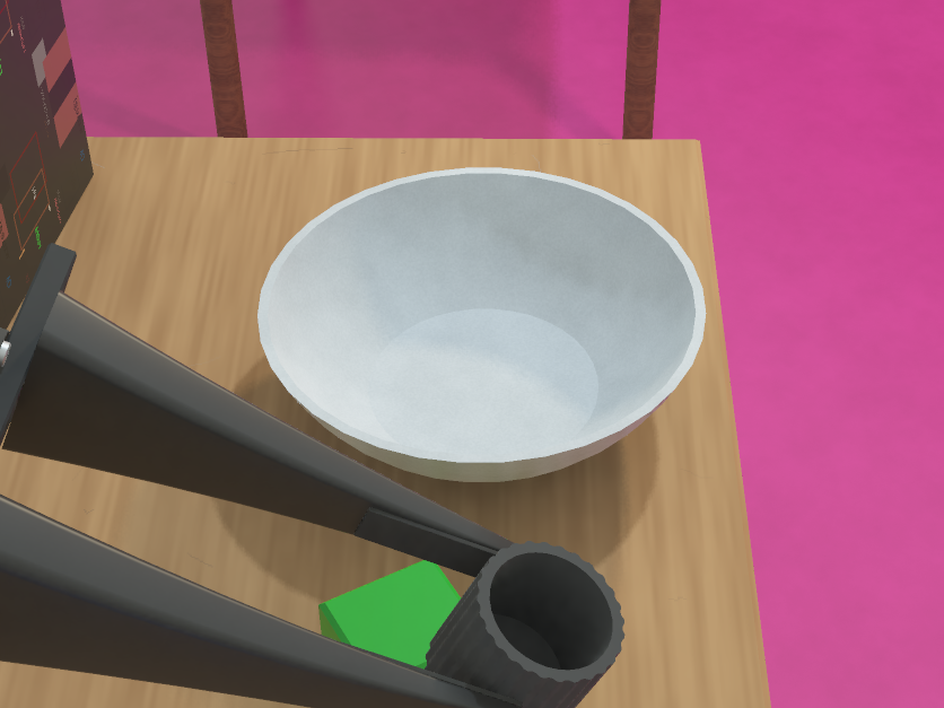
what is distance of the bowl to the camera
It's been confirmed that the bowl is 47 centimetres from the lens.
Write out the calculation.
Depth = 47.0 cm (as stated)
Answer: 47.0 cm
